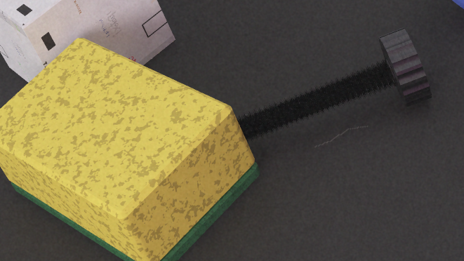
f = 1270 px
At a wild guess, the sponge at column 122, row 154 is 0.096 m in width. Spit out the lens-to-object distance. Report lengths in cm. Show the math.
Real span ≈ 7.0 cm
Edges: (71, 226), (167, 77)
Apparent span = sqrt((167 - 71)^2 + (226 - 77)^2) = 177 px
Distance from the camera = focal length * real span / apparent span = 1270 * 7.0 / 177 = 50.2 cm
